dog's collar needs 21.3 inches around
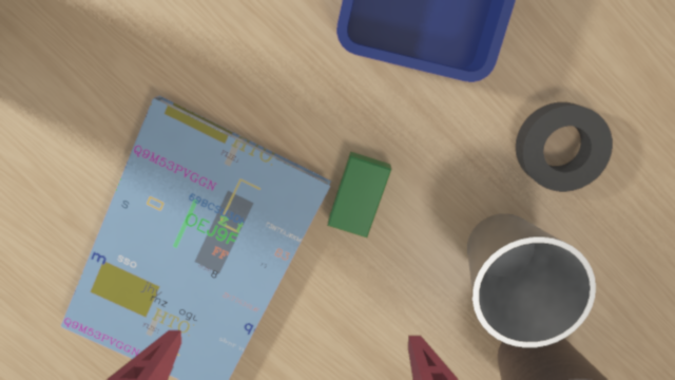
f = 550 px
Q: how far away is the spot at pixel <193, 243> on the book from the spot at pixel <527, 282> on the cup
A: Roughly 9.7 inches.
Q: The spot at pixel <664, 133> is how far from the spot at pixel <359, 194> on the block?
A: Just about 8.7 inches.
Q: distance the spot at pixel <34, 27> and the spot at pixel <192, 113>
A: They're about 4.8 inches apart.
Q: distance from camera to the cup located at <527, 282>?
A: I'd estimate 15.8 inches.
